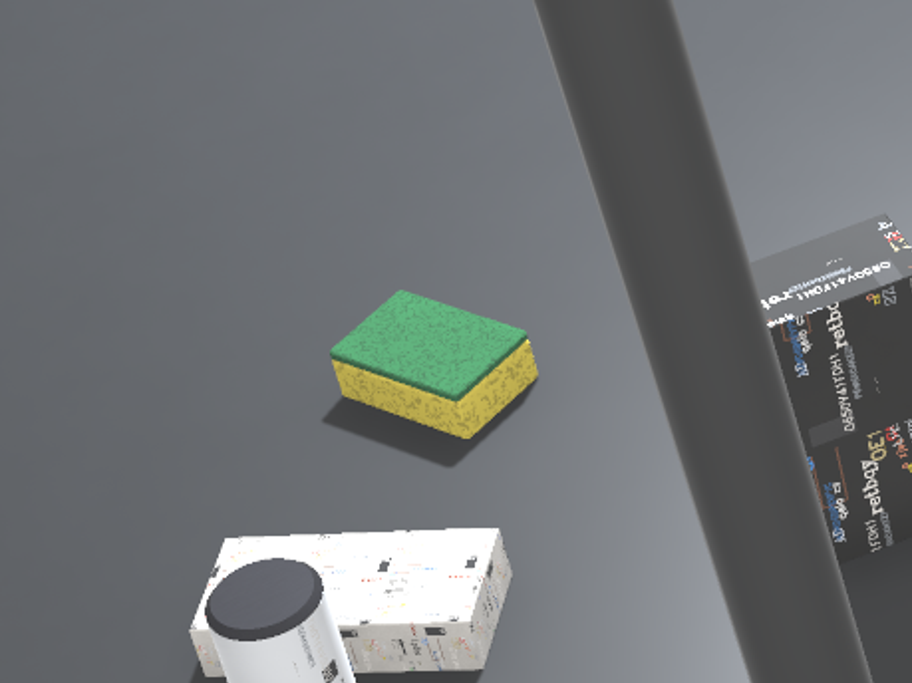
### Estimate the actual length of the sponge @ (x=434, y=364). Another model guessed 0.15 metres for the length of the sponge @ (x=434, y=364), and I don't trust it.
0.12 metres

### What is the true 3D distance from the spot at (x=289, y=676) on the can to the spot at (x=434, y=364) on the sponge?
0.34 metres

